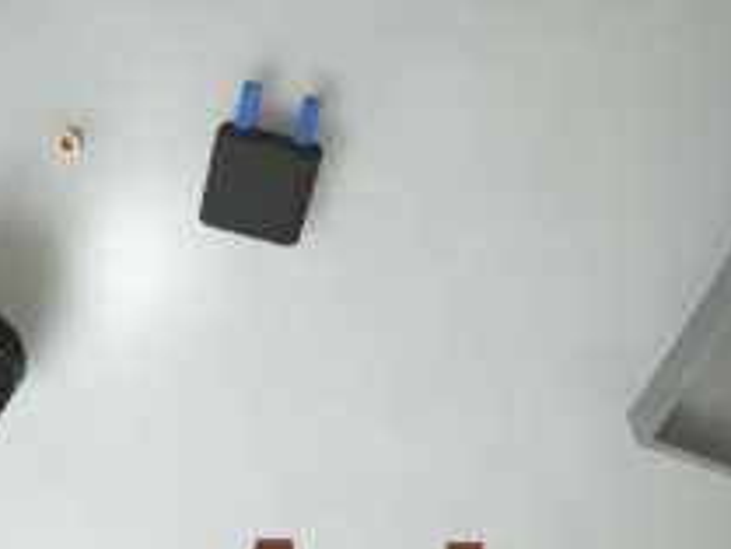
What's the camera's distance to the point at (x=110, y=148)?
290 millimeters

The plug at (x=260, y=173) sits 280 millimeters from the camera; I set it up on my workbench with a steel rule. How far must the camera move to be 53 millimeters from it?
227 millimeters

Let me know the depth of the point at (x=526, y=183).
293 millimeters

